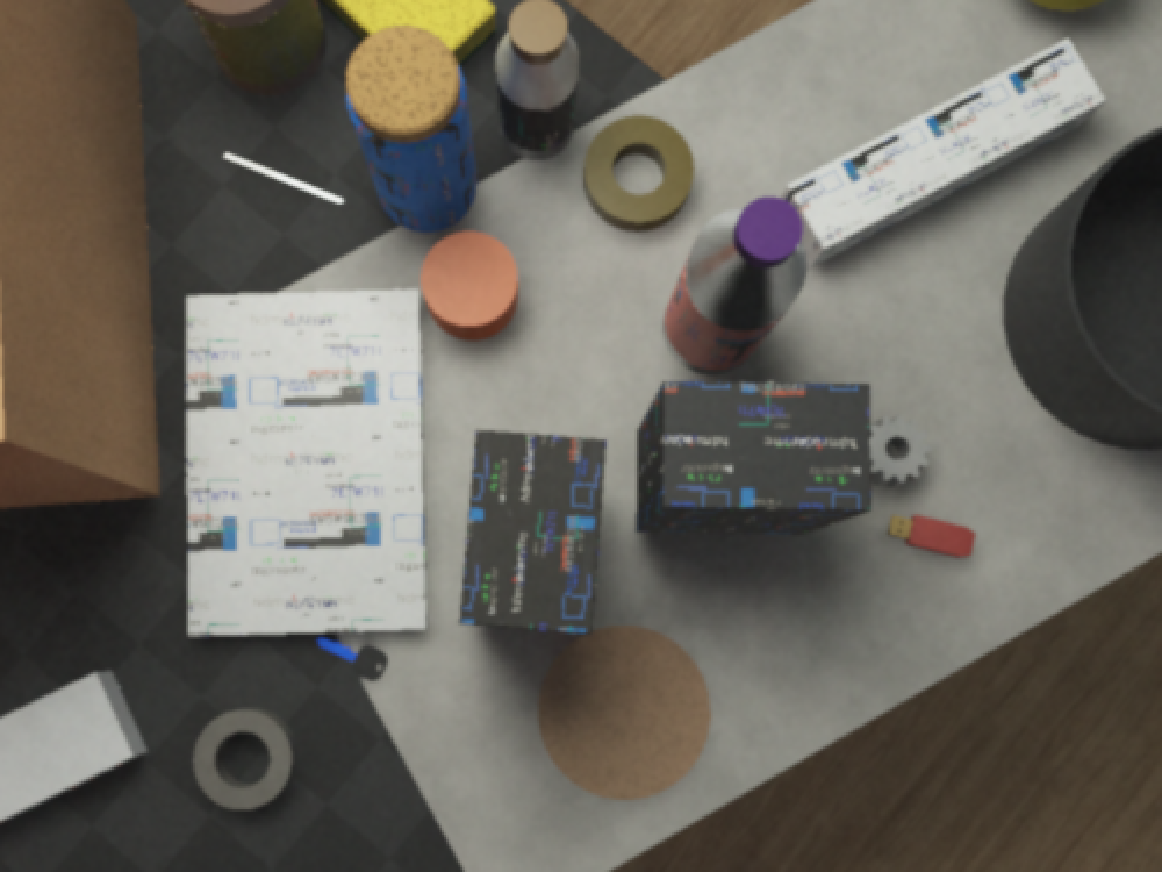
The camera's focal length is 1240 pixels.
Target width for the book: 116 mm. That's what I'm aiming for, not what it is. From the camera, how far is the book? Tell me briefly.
The z-distance from the camera to the book is 728 mm.
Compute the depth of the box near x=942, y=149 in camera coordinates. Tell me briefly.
The camera sees the box near x=942, y=149 at a depth of 722 mm.
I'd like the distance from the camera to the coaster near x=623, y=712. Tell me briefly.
The coaster near x=623, y=712 is at a depth of 724 mm.
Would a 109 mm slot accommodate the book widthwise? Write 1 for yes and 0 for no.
0
